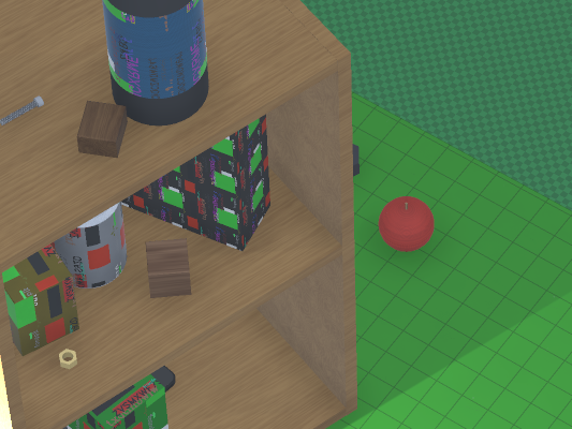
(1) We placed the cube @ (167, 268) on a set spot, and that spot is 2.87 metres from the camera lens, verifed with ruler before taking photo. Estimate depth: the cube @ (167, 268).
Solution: 2.87 metres from the camera.
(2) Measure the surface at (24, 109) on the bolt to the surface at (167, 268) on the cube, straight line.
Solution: Straight line: 0.23 metres.
